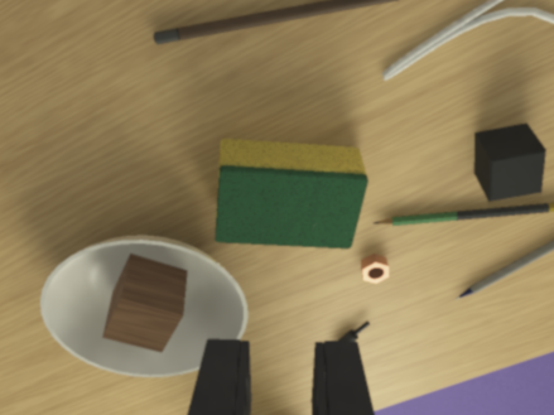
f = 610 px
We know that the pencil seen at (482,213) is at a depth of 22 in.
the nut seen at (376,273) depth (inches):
23.8
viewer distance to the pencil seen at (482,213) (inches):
22
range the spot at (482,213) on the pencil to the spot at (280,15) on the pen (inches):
10.5
